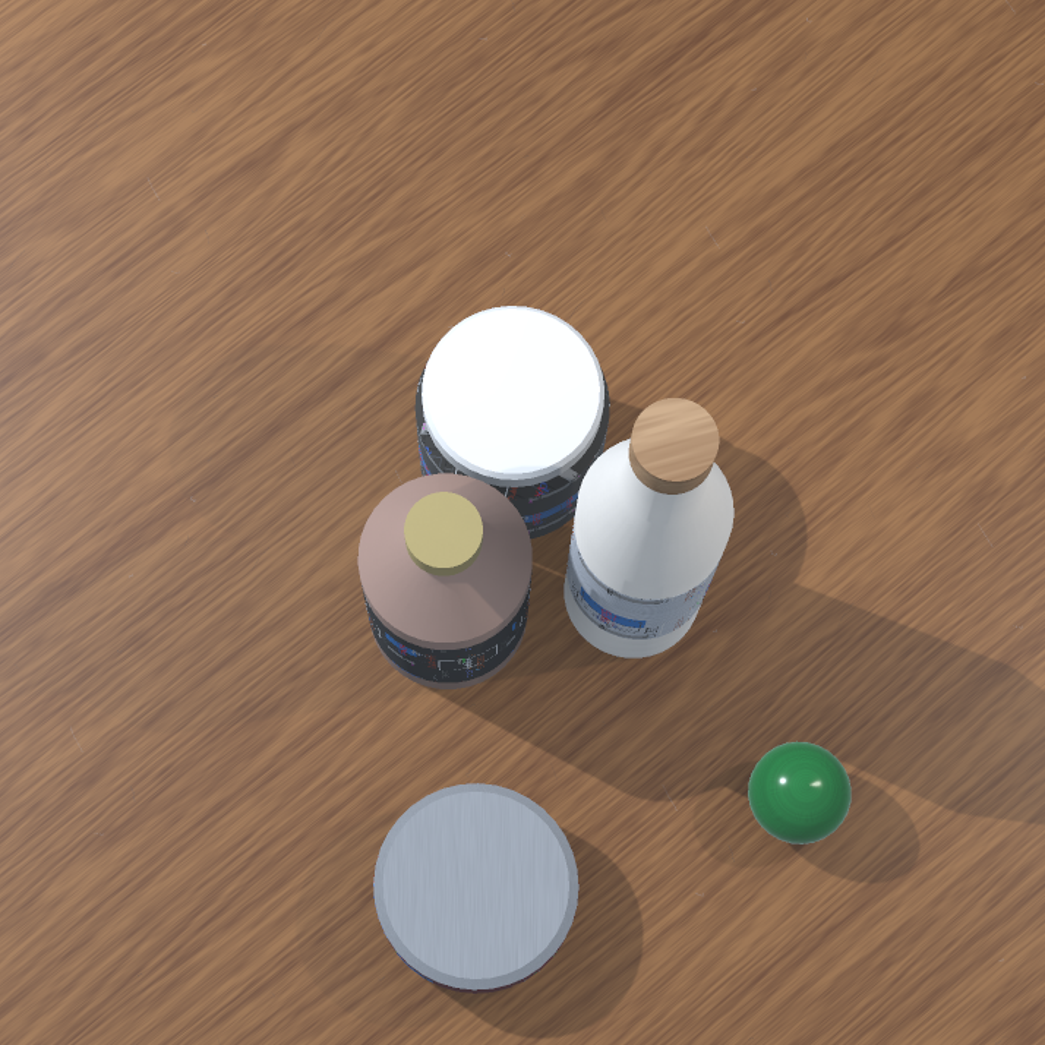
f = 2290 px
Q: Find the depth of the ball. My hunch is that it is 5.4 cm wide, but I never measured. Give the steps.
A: Physical span ≈ 4.2 cm
Opposite edges: (763, 757), (836, 829)
Span in pixels = √((836 - 763)² + (829 - 757)²) = 103 px
Depth = focal length · physical span / span in pixels = 2290 · 4.2 / 103 = 93.4 cm
